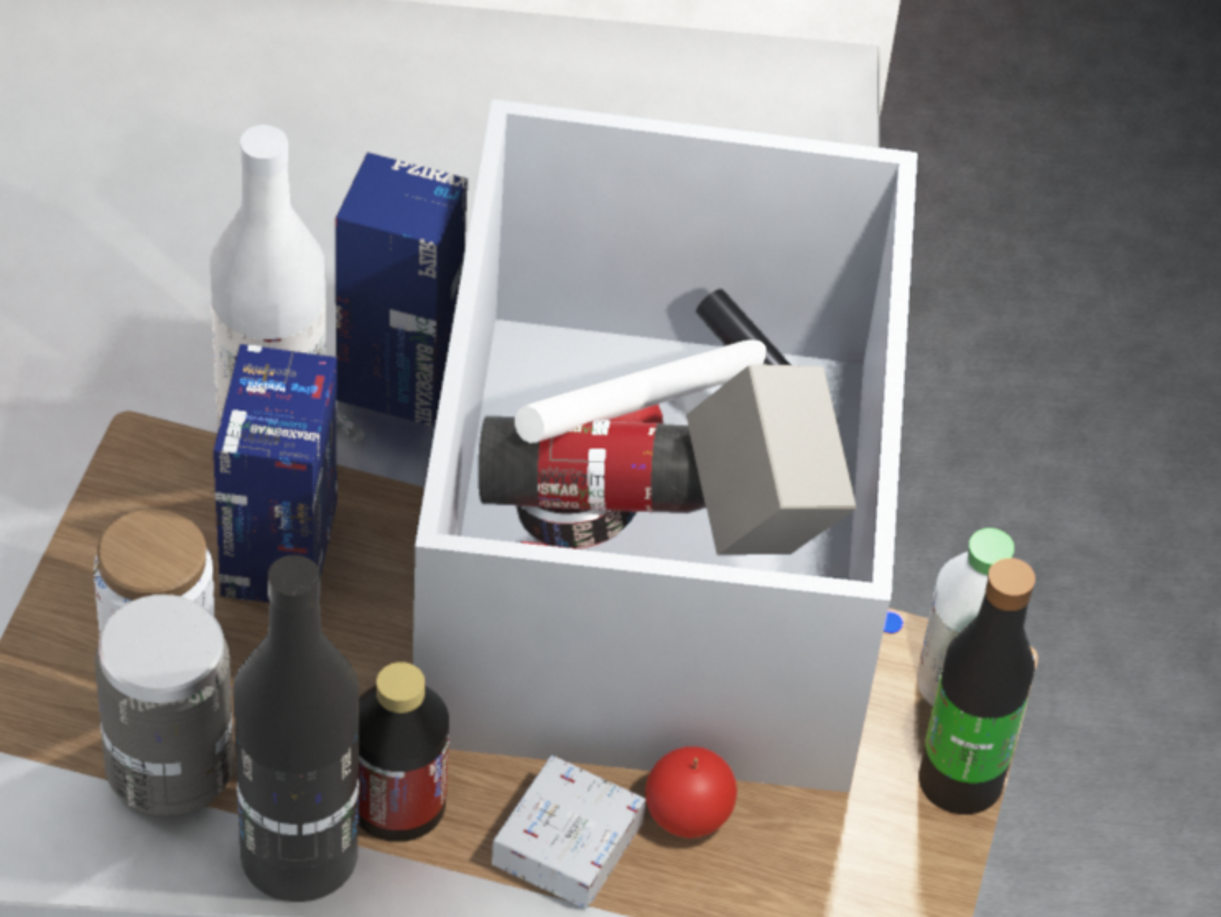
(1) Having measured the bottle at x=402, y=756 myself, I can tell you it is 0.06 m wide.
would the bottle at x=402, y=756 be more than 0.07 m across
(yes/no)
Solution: No
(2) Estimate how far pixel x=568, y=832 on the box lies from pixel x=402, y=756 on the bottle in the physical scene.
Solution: 0.14 m
